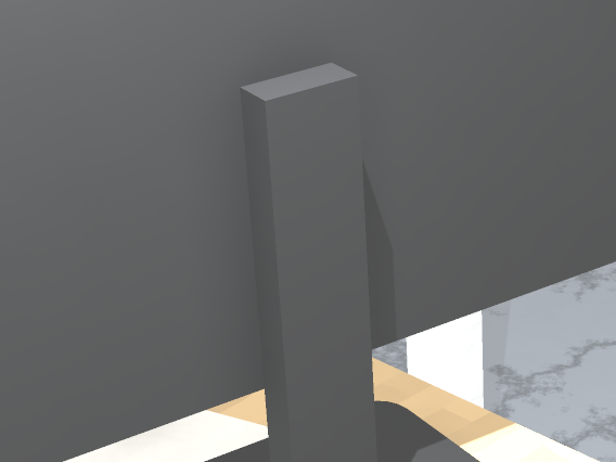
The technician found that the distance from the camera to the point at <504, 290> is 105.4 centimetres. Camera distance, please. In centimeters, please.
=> 105.4
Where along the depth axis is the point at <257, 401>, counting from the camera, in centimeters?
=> 117.2
